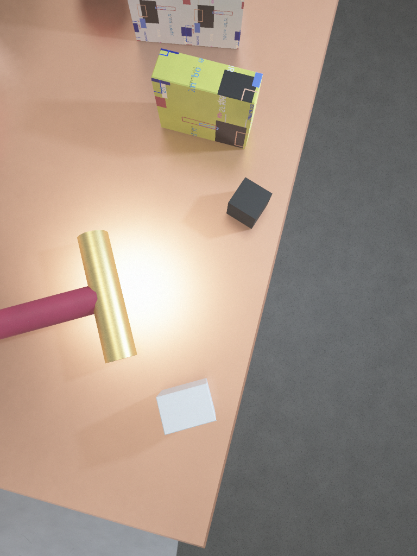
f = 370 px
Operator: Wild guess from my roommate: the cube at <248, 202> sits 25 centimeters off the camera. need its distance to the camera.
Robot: about 31.5 centimeters
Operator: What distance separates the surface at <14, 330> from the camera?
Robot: about 30.2 centimeters
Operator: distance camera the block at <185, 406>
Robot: about 27.5 centimeters
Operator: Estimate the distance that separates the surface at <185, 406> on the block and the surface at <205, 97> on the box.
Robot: about 24.1 centimeters
